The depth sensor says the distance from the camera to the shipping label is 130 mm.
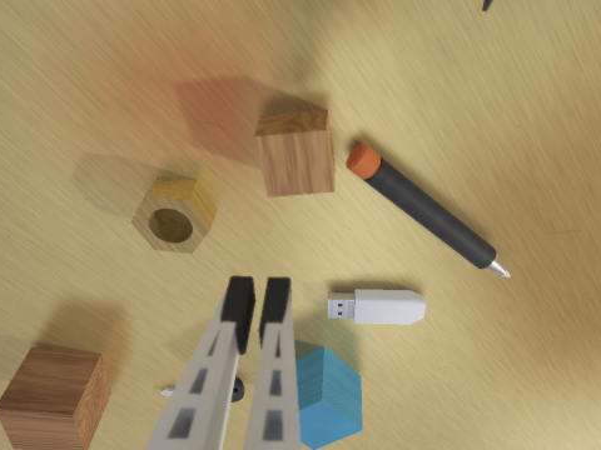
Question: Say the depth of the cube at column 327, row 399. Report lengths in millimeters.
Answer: 234 mm.

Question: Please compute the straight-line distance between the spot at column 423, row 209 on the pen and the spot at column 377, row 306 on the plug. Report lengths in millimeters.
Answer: 56 mm.

